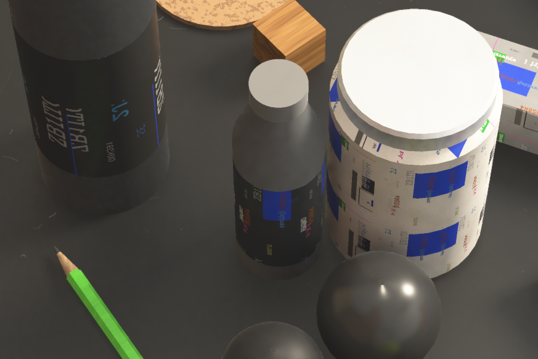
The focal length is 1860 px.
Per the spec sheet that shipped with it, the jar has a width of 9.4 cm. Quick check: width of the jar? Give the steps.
Real size: about 9.4 cm (your figure)
So the width is 9.4 cm.
